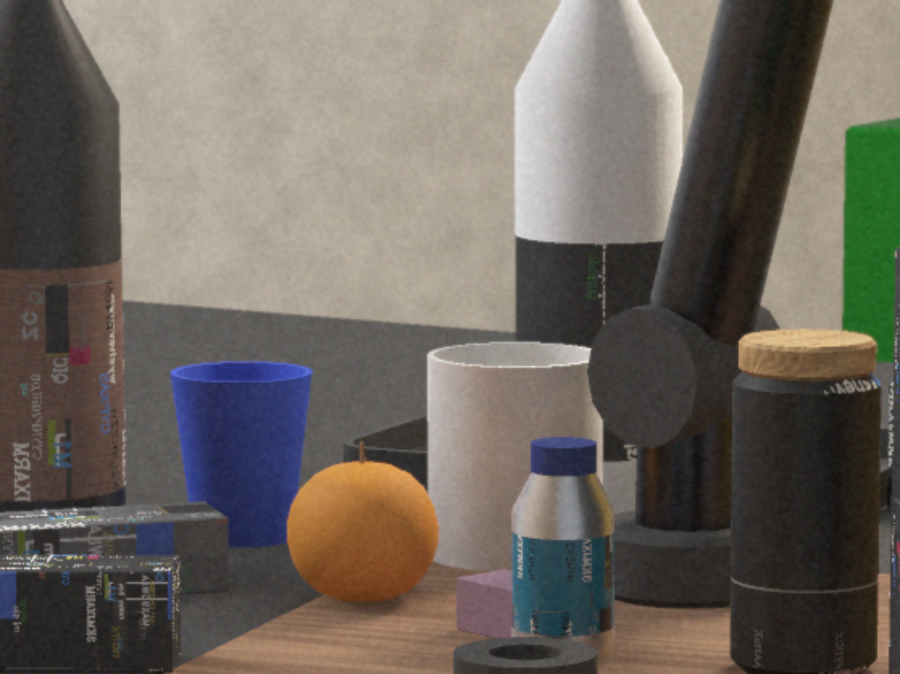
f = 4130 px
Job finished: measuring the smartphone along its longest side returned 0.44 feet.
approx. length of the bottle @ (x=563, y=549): 0.3 feet
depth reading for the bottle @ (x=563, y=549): 6 feet
